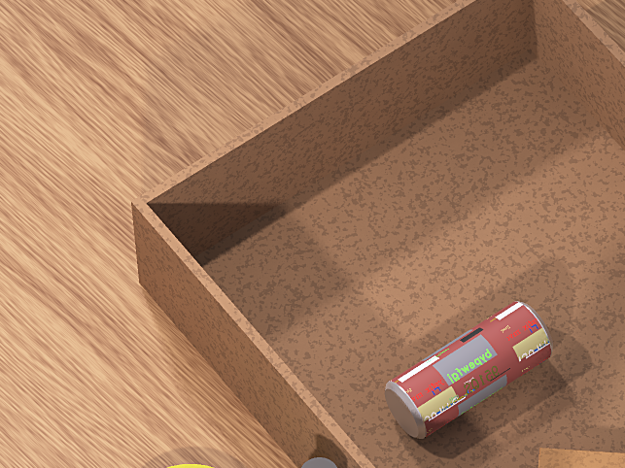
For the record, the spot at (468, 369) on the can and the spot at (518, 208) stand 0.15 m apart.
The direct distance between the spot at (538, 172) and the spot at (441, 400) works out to 0.2 m.
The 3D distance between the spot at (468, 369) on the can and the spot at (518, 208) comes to 0.15 m.
